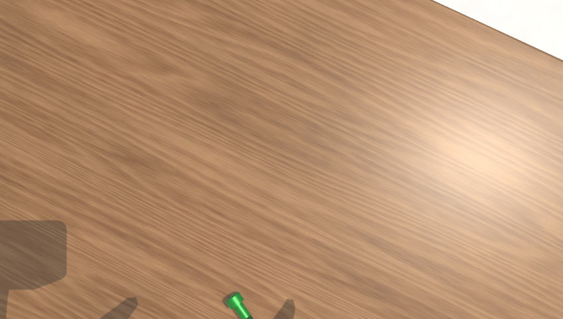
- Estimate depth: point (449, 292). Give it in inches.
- around 8.8 in
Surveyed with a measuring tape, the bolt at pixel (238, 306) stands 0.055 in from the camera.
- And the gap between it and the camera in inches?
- Roughly 8.6 in. The 0.055 in figure must have the wrong number or unit.
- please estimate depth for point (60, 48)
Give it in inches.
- around 9.3 in
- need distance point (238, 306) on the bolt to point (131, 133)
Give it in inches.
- around 3.9 in
